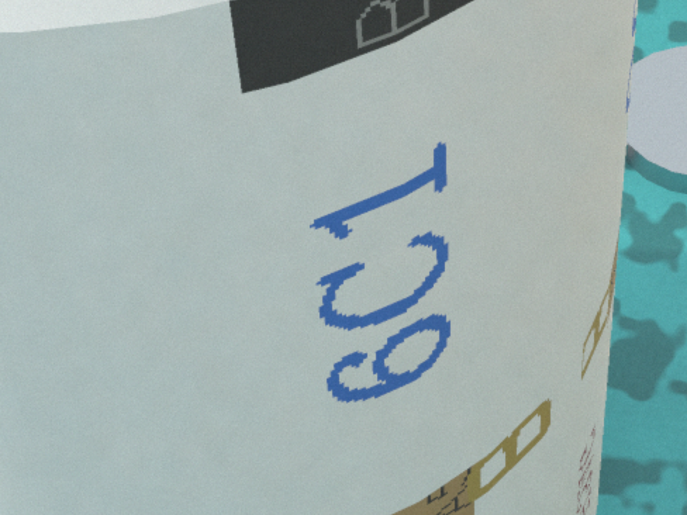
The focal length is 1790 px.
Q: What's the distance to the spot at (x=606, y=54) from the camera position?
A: 5.3 in
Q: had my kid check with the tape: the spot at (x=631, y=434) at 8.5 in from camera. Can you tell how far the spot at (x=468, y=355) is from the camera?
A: 5.5 in
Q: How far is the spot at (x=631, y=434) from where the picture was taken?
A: 8.5 in
